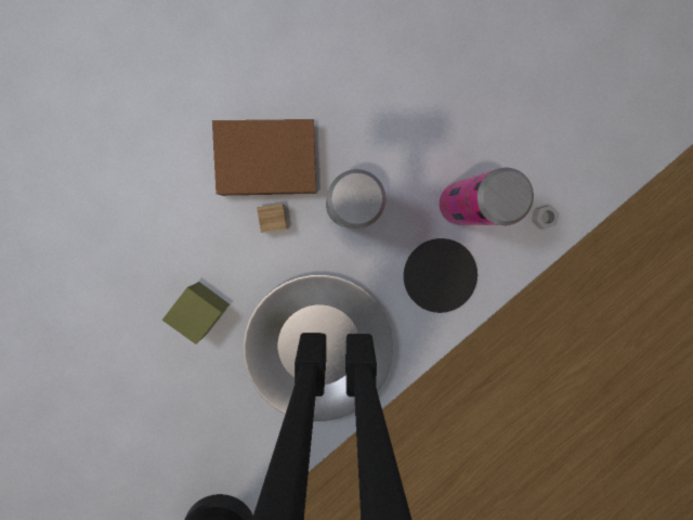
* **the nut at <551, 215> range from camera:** 514 millimeters
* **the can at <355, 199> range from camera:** 372 millimeters
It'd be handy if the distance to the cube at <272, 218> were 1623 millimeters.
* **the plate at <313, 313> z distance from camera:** 510 millimeters
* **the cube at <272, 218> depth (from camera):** 473 millimeters
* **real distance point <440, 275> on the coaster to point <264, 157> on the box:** 251 millimeters
